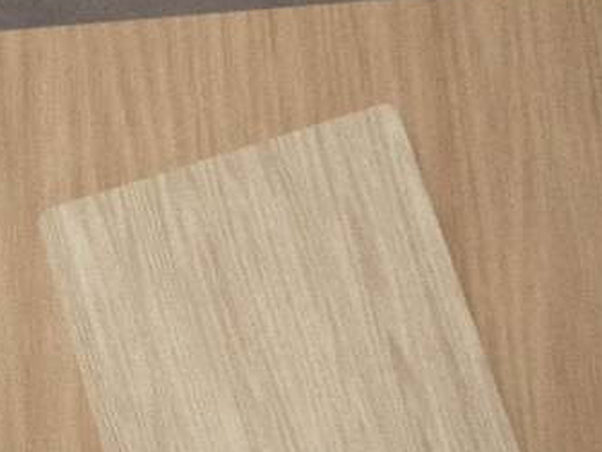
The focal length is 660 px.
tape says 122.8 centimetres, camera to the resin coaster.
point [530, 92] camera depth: 53.2 centimetres
